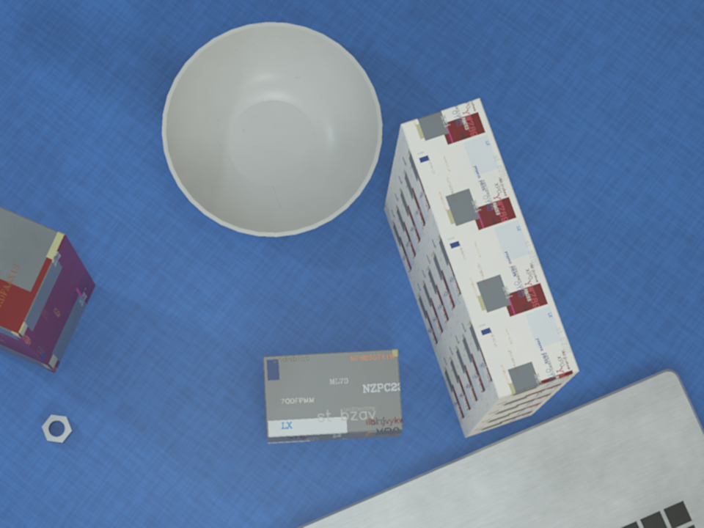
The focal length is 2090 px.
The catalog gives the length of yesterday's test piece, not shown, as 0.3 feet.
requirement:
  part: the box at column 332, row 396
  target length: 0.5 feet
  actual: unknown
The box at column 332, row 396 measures 0.2 feet across.
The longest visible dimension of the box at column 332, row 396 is 0.3 feet.
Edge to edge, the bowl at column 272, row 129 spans 0.5 feet.
